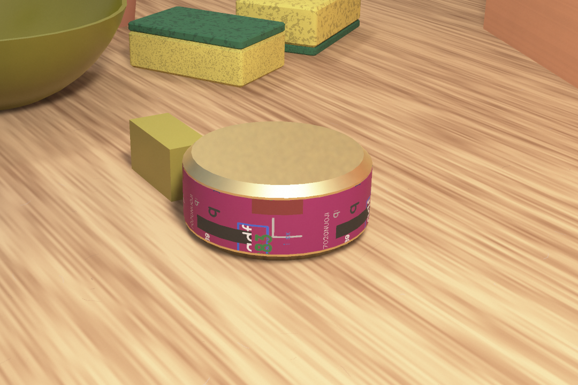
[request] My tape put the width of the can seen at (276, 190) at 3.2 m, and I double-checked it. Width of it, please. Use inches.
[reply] It looks closer to 3.2 in, so I'd double-check that 3.2 m.
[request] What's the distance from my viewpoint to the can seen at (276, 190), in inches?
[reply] 14.9 in
